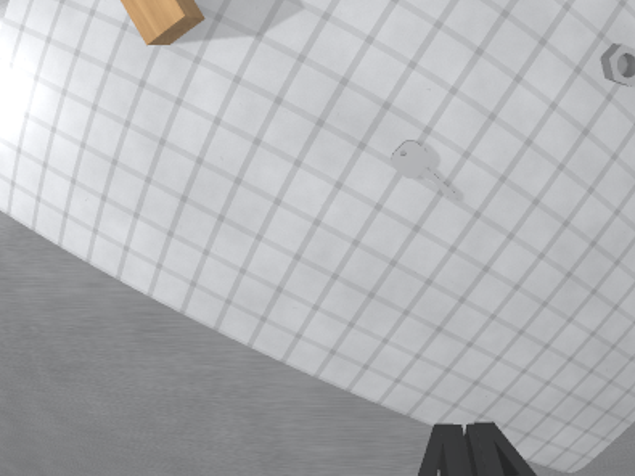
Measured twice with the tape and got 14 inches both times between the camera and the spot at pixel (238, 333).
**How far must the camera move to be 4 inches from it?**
10 inches

